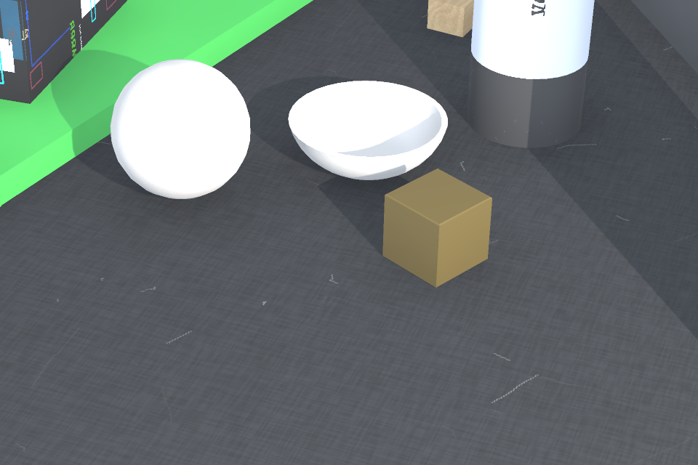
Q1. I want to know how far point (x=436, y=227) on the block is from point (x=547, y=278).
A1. roughly 6.2 cm

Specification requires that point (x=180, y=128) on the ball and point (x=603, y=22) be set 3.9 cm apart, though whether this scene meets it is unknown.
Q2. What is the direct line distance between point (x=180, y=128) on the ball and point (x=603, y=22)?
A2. I get 31.8 cm.

